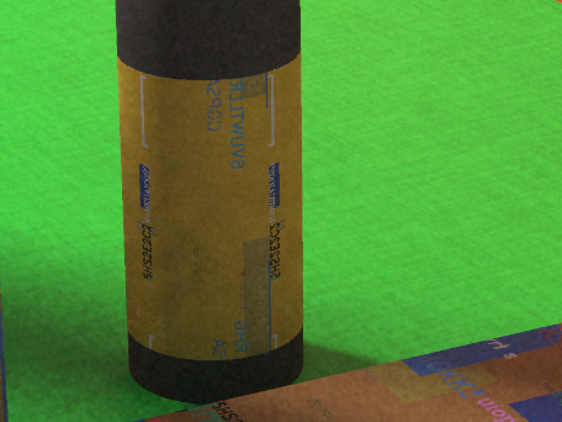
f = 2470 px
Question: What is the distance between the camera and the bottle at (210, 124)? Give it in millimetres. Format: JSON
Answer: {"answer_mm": 718}

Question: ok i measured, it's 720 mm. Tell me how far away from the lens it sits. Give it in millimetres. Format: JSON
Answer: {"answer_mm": 720}

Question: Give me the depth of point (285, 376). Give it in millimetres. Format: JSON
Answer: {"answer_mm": 765}

